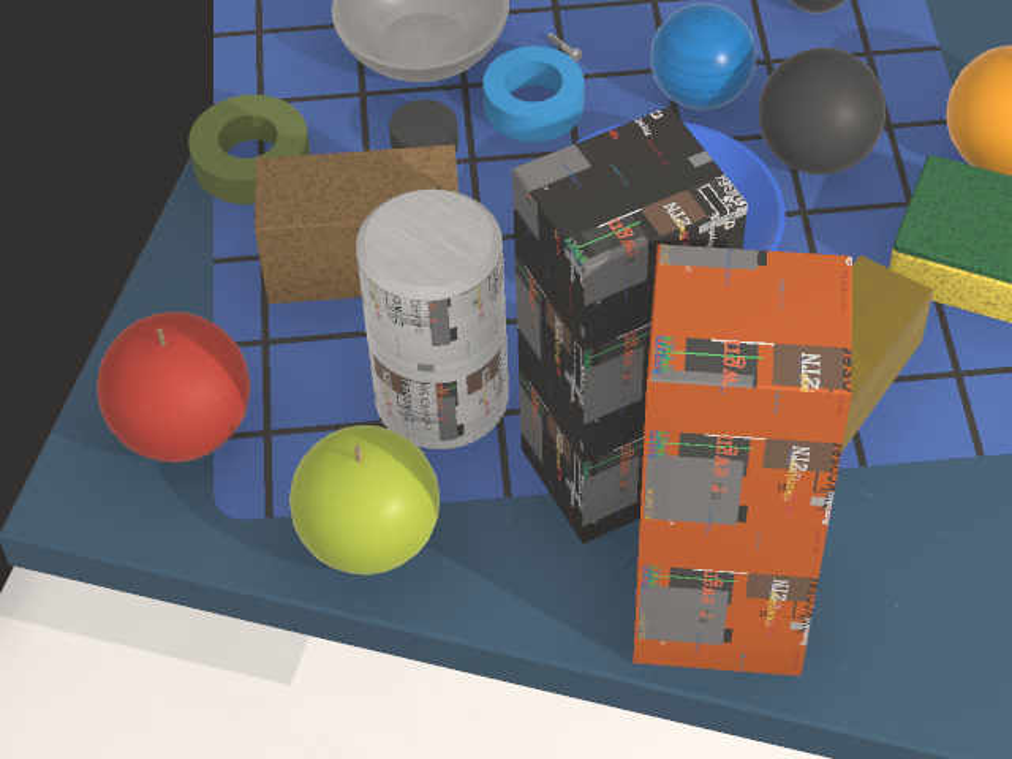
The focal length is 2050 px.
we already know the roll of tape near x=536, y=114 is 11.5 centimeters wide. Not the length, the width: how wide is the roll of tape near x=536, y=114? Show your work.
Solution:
Actual size ≈ 11.5 cm (given)
Answer: 11.5 cm
